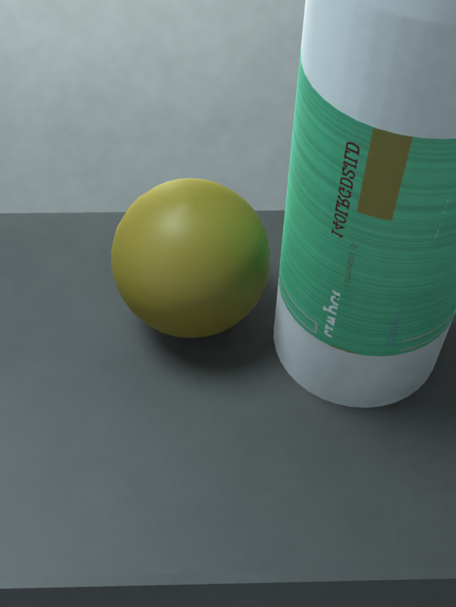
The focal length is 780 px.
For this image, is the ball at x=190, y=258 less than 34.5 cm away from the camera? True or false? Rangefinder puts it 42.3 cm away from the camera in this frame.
False
